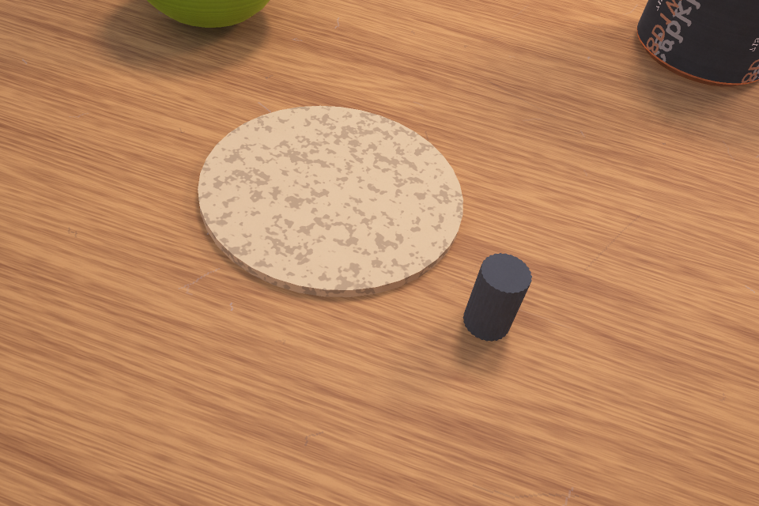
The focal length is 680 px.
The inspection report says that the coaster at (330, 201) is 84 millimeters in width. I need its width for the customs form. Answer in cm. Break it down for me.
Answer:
Real span = 8.4 cm (as stated)
There's nothing to calculate: the width is 8.4 cm.
